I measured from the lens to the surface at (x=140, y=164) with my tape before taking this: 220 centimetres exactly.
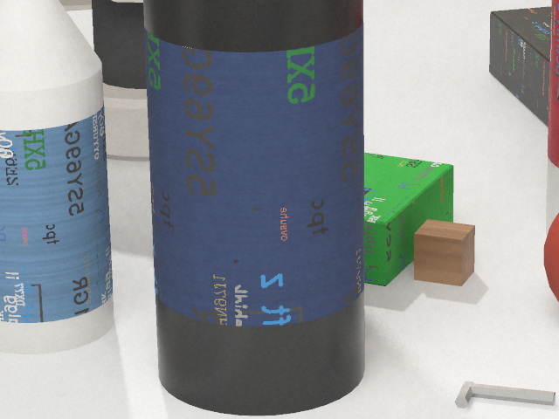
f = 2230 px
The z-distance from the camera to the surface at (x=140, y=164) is 220 centimetres.
